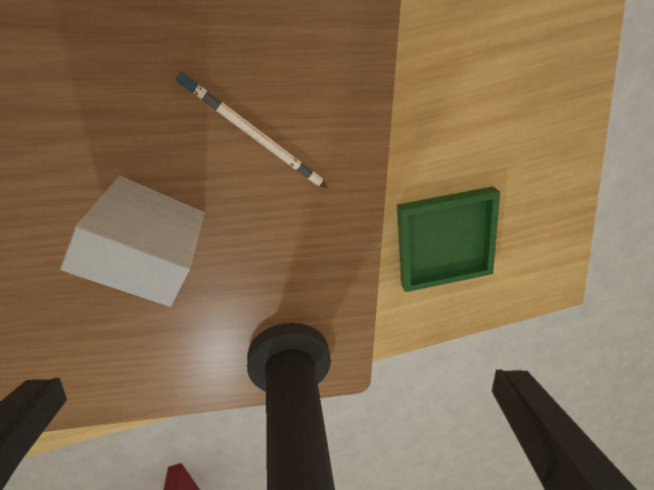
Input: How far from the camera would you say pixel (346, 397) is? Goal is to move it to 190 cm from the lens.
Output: Approximately 151.9 cm.
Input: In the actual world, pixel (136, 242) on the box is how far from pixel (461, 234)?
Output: Approximately 29.4 cm.
